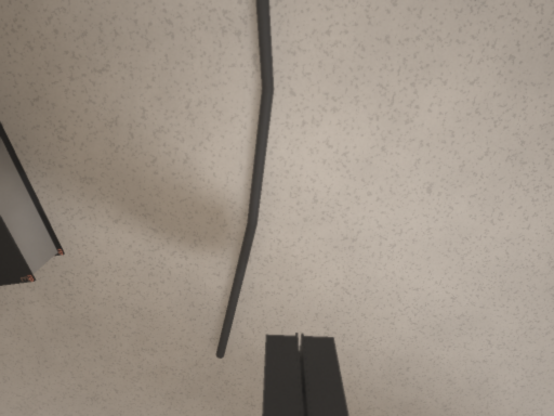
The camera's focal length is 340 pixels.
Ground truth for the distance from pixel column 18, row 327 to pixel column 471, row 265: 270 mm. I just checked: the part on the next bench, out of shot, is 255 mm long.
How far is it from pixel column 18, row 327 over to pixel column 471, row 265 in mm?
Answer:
270
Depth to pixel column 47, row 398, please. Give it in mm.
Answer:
234
